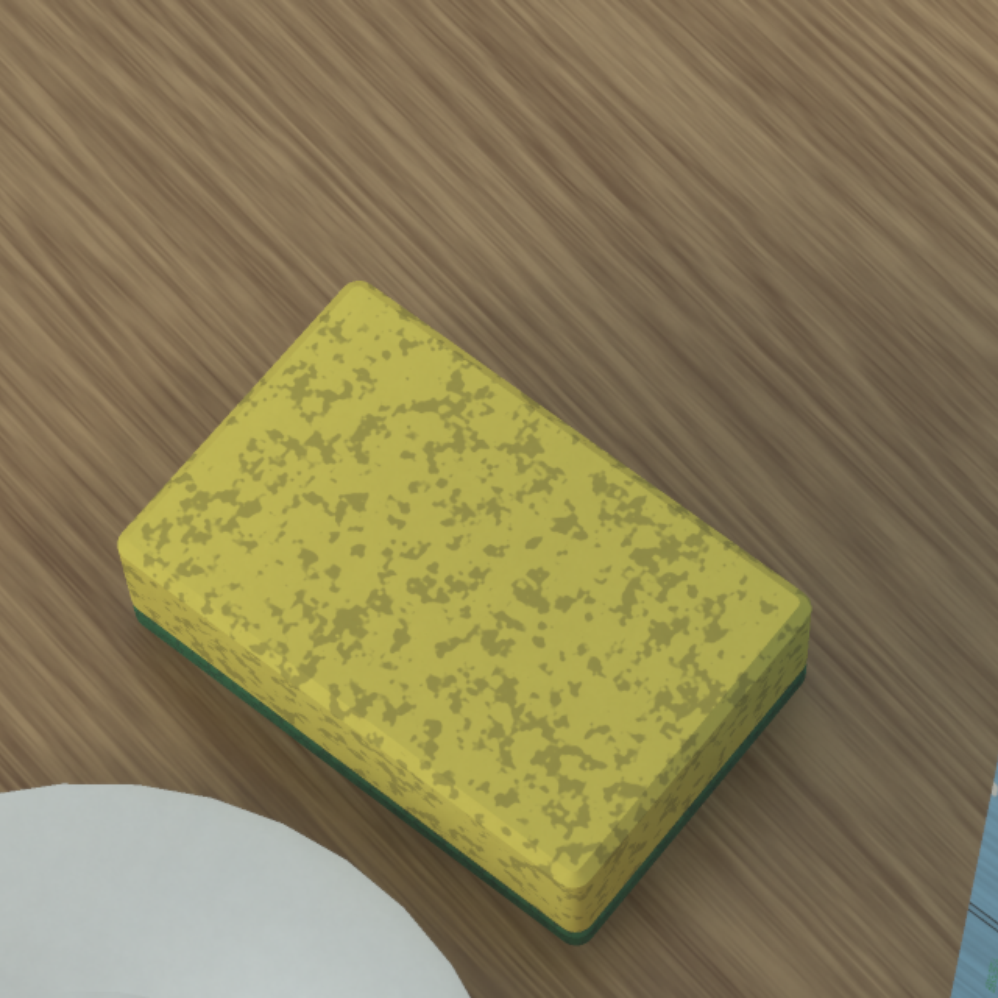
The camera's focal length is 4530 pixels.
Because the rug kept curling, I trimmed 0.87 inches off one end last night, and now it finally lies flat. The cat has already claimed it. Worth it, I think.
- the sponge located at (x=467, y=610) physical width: 2.7 inches
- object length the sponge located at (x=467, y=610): 4 inches
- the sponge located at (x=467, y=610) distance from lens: 29.1 inches
